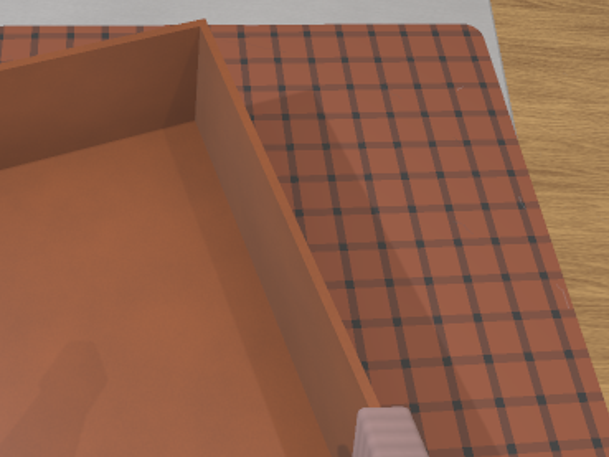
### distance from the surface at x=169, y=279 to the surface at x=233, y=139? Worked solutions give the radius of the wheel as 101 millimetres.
56 millimetres

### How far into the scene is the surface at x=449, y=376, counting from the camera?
245 millimetres

